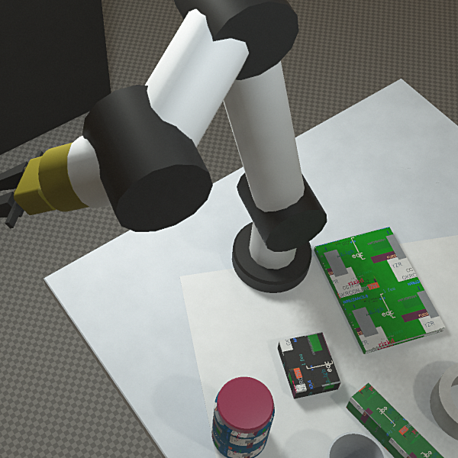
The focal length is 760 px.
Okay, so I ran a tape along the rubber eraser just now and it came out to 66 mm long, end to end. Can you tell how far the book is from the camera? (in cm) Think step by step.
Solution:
True span: about 20.4 cm
Endpoints: (354, 236), (405, 342)
Span in the image = sqrt((405 - 354)^2 + (342 - 236)^2) = 118 px
Depth = focal length * true span / span in the image = 760 * 20.4 / 118 = 131.4 cm
